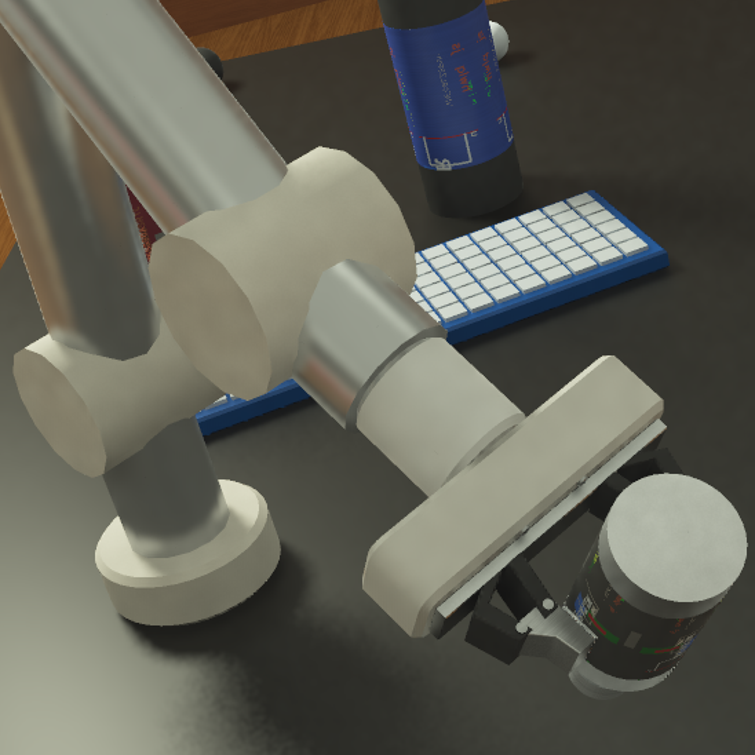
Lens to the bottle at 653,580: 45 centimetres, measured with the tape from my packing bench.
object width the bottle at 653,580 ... 4 centimetres
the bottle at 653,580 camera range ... 45 centimetres
